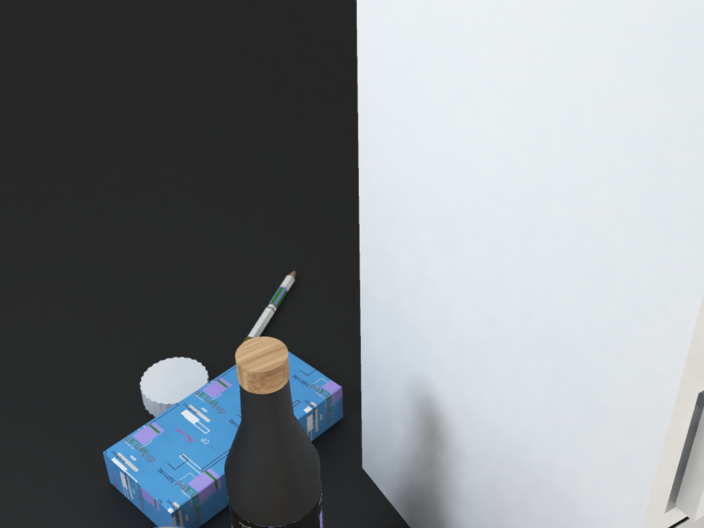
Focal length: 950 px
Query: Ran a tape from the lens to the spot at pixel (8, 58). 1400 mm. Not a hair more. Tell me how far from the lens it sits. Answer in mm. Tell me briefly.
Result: The stated value is 1400 mm.
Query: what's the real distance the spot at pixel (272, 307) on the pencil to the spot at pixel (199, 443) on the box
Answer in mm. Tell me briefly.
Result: It comes to 205 mm.
